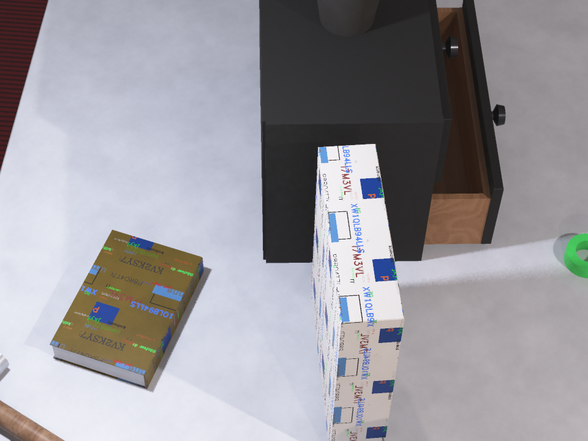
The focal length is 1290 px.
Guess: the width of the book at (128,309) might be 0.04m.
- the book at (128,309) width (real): 0.12m
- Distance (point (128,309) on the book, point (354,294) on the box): 0.37m
